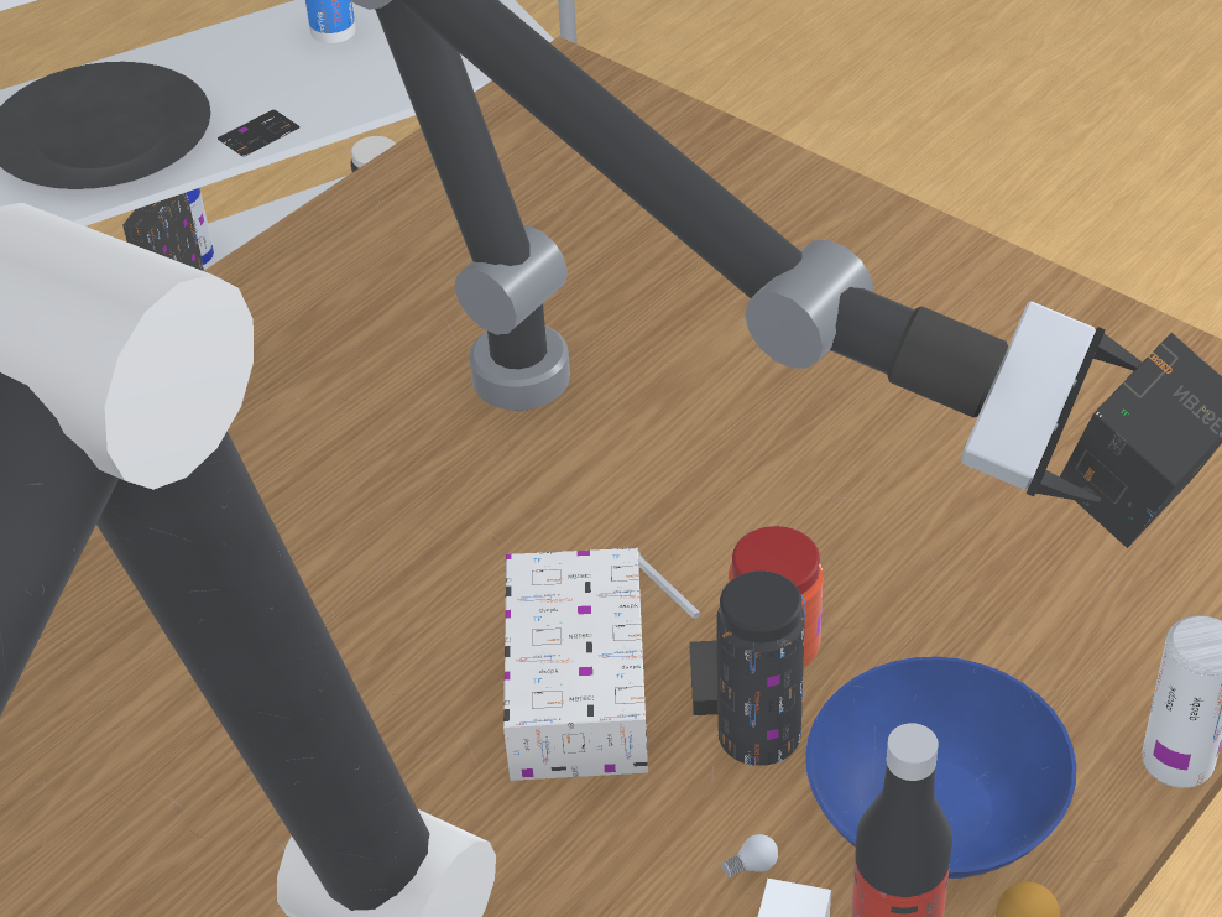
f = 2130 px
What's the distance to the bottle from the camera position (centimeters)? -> 130 centimetres
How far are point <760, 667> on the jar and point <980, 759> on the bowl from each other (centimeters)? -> 19 centimetres
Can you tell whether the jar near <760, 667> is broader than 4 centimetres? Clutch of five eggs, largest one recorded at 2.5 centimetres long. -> Yes
